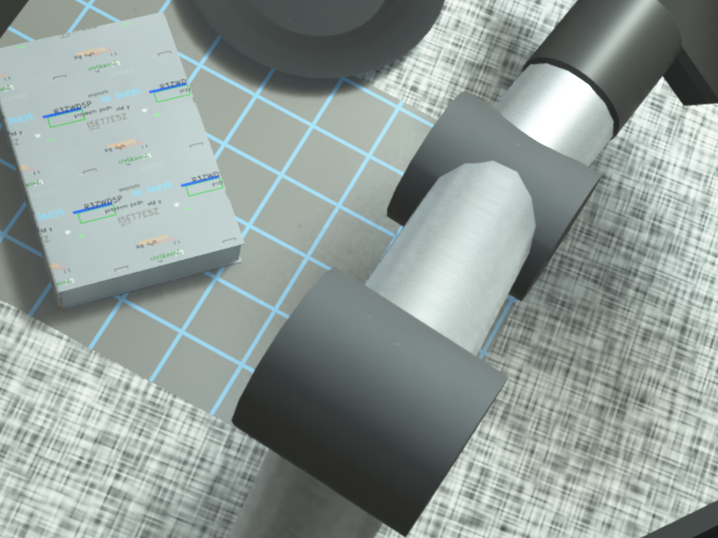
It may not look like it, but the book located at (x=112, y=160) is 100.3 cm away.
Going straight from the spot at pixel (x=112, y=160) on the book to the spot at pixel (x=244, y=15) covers 14.2 cm.
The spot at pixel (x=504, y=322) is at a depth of 102.3 cm.
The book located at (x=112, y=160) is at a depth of 100.3 cm.
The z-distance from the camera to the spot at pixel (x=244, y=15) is 107.6 cm.
